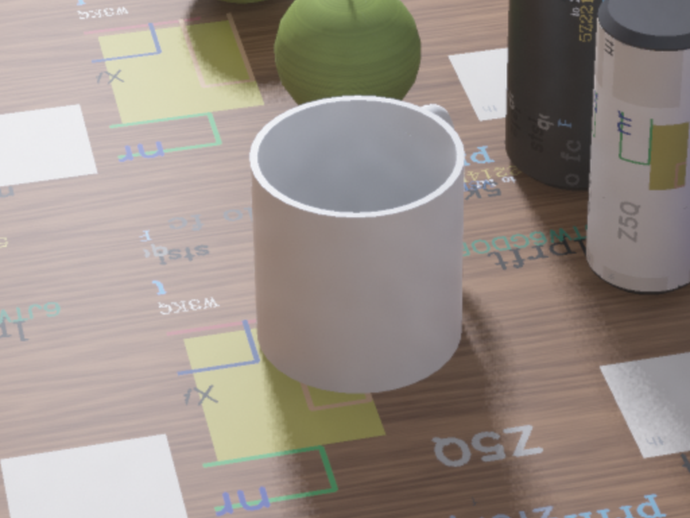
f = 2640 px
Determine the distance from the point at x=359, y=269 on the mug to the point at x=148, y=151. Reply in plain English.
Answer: It comes to 21.8 cm.
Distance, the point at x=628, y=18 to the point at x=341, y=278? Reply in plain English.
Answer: Around 16.2 cm.
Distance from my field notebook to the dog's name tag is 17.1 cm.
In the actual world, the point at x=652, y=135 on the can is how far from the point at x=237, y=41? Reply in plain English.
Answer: ~30 cm
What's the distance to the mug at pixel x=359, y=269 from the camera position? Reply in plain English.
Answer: It's roughly 107.4 cm from the lens.
